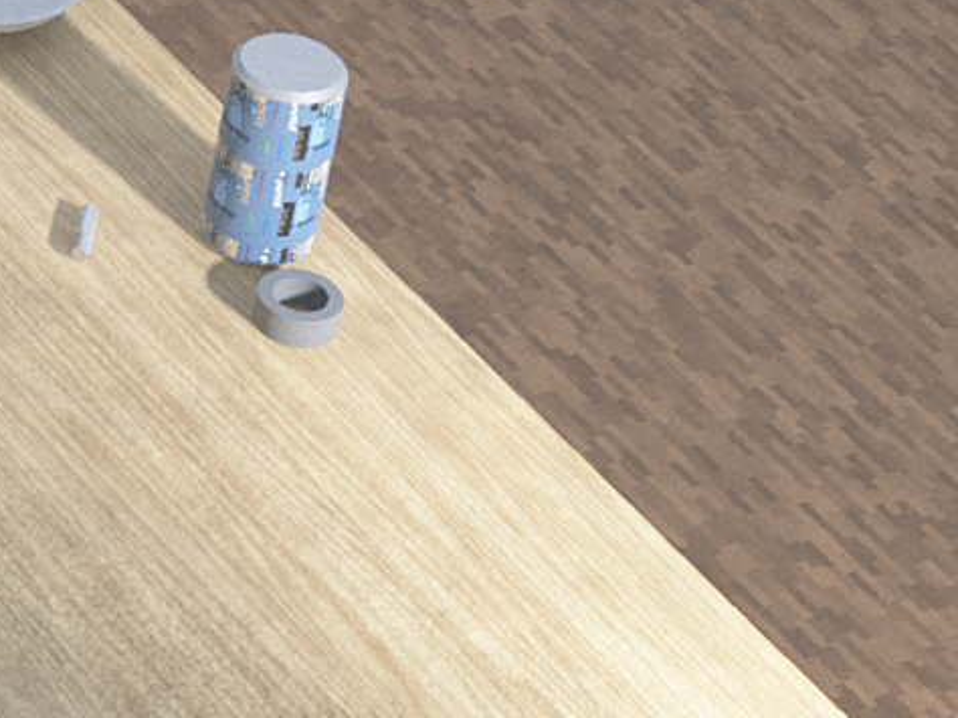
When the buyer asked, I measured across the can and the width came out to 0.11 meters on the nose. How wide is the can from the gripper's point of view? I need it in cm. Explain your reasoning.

True span = 11.0 cm (given)
There's nothing to calculate: the width is 11.0 cm.
